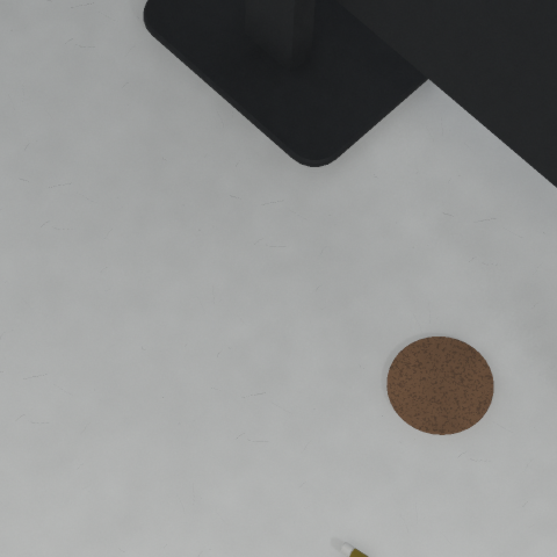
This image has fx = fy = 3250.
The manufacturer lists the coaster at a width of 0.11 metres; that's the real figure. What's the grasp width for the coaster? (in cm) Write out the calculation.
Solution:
True size = 11.0 cm (as stated)
So the width is 11.0 cm.
